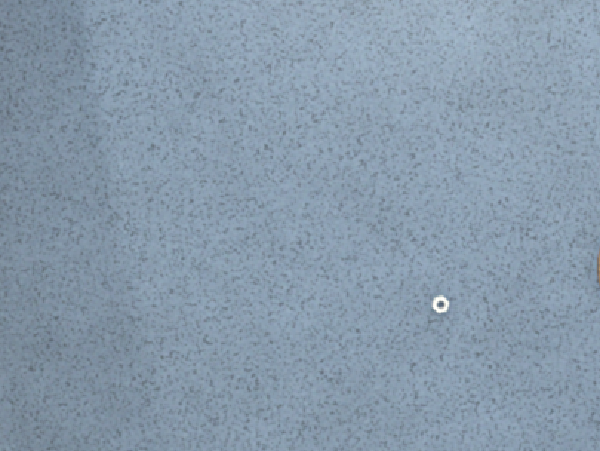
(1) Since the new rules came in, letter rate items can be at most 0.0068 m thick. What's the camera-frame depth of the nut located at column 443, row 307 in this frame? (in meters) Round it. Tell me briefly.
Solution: About 0.43 m.
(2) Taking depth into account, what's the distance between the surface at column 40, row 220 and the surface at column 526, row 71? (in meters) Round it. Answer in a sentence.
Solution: It's about 0.34 m.
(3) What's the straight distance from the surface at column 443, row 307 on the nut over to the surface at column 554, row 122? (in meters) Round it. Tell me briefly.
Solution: 0.14 m
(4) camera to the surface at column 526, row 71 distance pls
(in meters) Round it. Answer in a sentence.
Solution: It's 0.41 m away.
